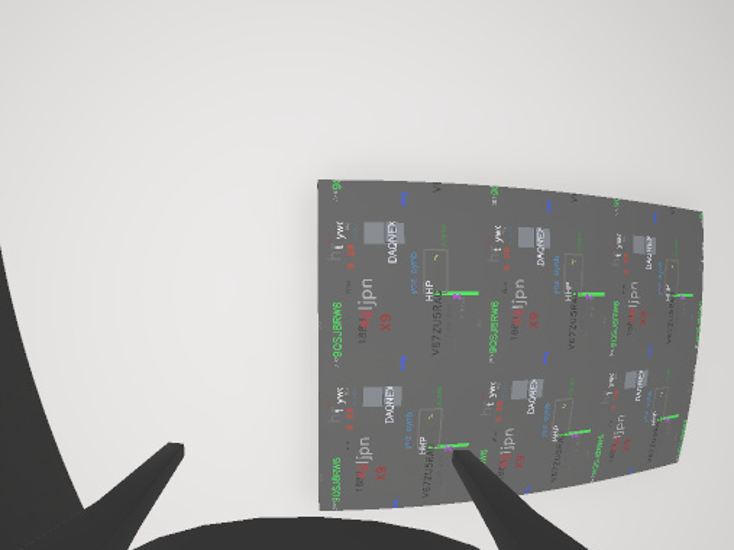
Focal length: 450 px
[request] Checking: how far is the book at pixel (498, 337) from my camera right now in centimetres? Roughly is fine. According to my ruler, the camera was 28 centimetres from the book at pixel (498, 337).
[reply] 28 centimetres
